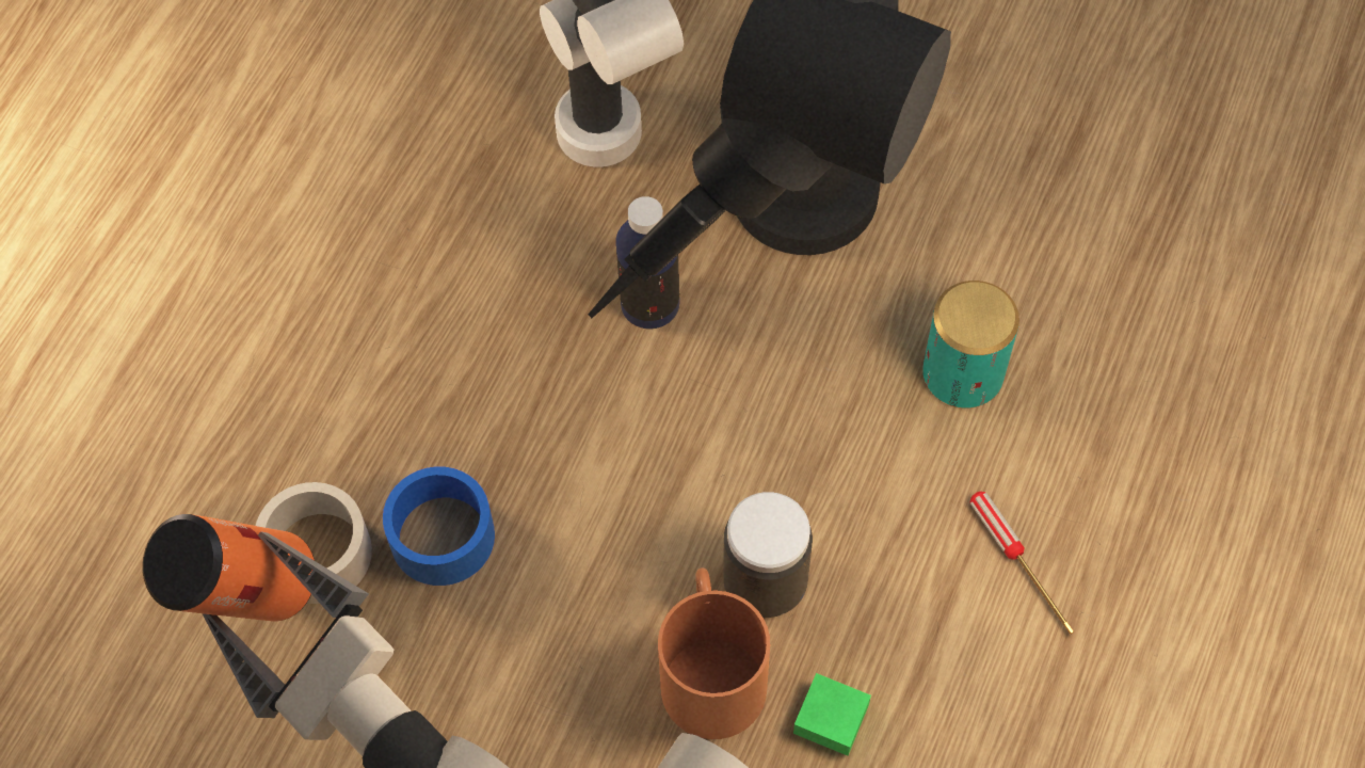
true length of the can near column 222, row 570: 0.3 feet
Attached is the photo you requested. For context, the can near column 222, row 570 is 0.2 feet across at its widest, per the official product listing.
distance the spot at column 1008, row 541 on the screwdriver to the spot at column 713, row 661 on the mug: 0.9 feet
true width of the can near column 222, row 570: 0.2 feet
